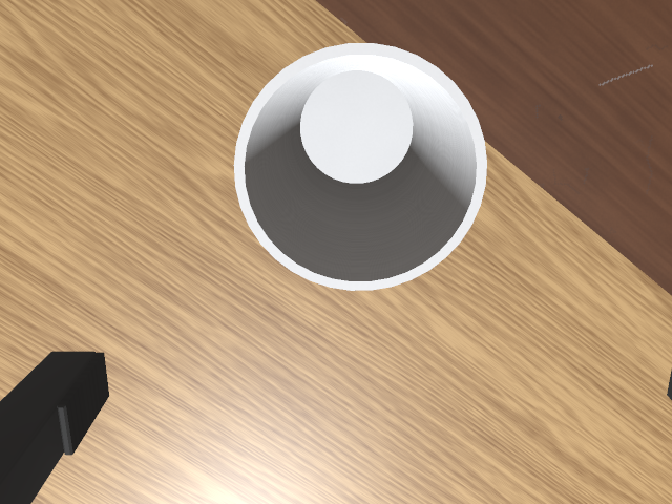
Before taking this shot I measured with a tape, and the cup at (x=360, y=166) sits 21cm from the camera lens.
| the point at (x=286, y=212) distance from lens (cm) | 17.1 |
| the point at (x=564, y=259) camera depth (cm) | 22.5 |
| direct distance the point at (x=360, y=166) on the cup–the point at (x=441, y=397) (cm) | 9.4 |
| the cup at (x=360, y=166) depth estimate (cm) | 21 |
